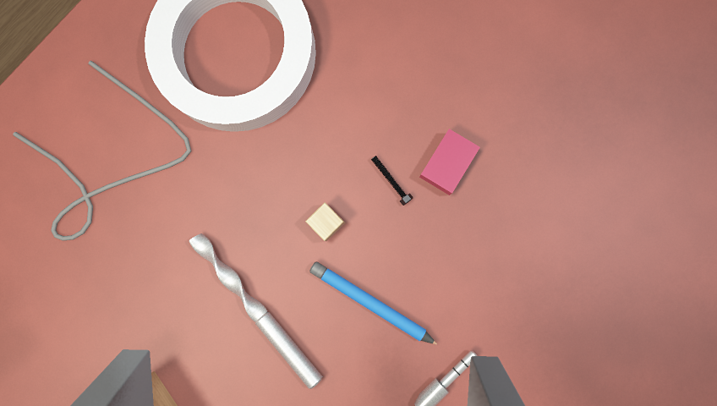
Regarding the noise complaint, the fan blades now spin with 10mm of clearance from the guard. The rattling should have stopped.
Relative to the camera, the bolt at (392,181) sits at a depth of 380mm.
